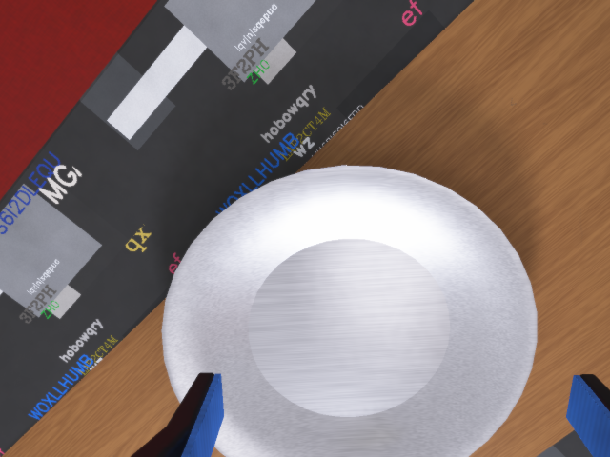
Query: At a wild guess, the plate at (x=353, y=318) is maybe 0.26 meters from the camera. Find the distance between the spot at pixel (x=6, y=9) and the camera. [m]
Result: Measured from the camera, the spot at pixel (x=6, y=9) is 1.049 m away.
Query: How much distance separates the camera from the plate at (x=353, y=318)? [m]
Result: The z-distance from the camera to the plate at (x=353, y=318) is 0.322 m.
